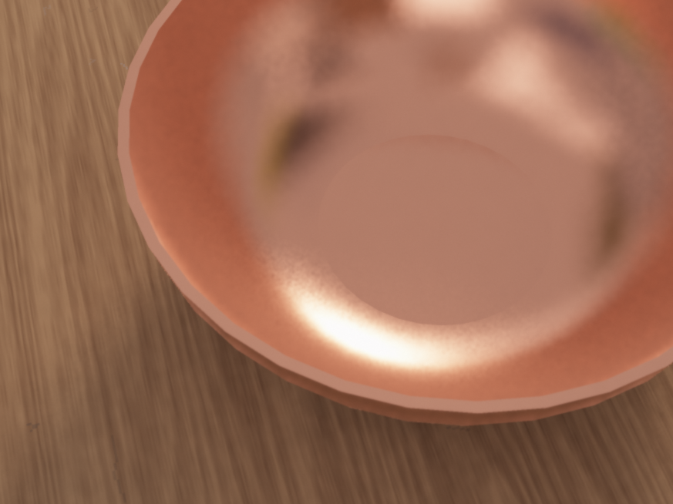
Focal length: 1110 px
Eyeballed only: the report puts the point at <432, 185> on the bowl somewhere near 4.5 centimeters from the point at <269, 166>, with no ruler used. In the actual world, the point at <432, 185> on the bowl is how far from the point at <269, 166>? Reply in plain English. About 5.2 centimeters apart.
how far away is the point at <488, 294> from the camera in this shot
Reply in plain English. Around 33 centimeters.
